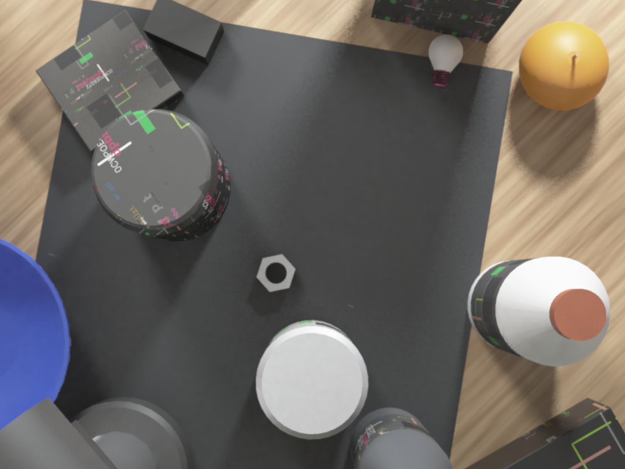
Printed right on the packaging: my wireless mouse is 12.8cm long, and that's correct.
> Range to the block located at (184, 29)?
~79.2cm
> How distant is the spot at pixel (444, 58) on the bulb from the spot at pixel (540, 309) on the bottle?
~23.8cm
